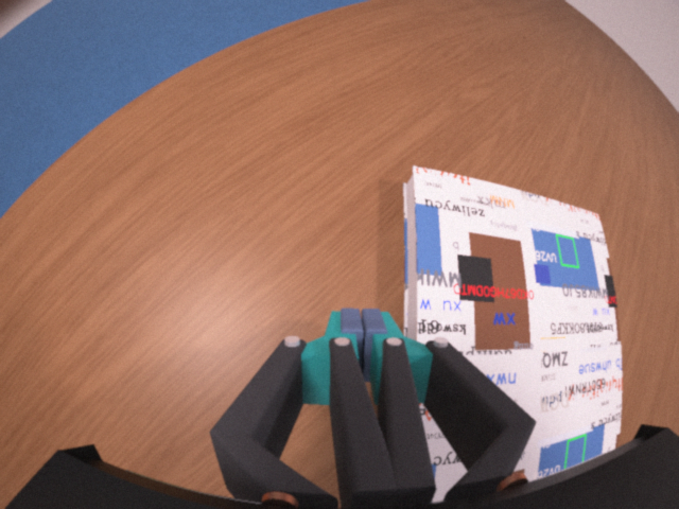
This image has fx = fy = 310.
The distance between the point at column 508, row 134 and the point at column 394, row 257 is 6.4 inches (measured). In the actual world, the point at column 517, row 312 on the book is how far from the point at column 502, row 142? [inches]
5.7 inches
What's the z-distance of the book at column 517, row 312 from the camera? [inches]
It's 5.7 inches away.
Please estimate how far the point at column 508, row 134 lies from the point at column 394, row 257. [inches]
The stated value is 6.4 inches.
